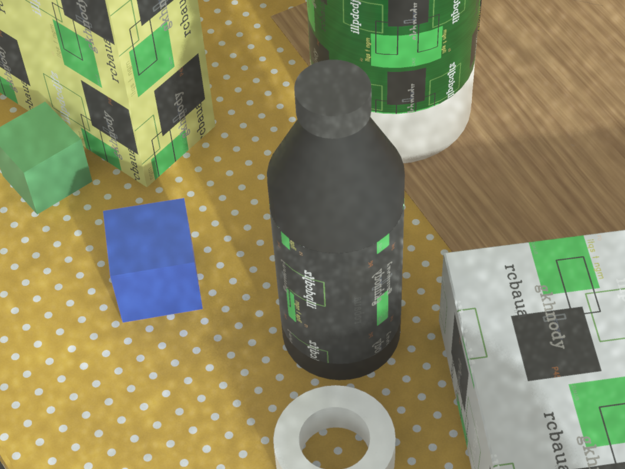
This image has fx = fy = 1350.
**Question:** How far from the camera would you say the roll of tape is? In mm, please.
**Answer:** ~622 millimeters

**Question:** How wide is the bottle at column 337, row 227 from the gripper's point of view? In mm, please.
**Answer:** ~56 millimeters

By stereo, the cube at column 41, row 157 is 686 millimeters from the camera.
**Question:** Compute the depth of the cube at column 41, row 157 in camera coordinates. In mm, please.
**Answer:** 686 millimeters

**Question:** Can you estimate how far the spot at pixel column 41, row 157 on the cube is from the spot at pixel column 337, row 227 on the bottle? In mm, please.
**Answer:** ~208 millimeters

